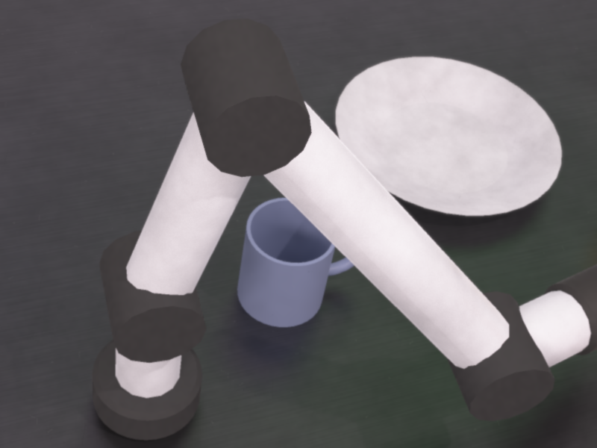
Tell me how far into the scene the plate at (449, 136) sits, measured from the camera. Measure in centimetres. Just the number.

107.2

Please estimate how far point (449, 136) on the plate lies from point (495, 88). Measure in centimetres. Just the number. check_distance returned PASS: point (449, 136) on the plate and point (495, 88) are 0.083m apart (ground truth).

8.3

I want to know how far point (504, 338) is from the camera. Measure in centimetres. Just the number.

73.5

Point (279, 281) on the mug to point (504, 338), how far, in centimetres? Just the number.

19.7

